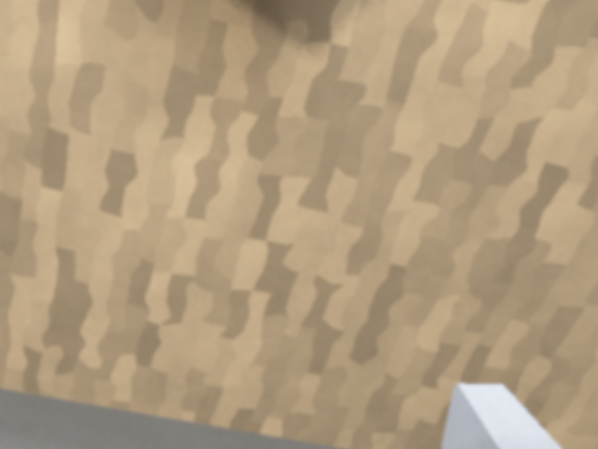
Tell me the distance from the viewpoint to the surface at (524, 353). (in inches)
~20.5 inches

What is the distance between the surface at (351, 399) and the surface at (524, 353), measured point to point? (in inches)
~4 inches

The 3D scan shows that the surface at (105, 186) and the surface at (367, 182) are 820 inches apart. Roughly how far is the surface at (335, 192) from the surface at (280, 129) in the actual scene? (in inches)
~1.8 inches

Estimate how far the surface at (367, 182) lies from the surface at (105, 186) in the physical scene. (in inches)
Roughly 5.2 inches. The 820 inches figure must have the wrong number or unit.

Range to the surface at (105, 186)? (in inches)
~17.5 inches

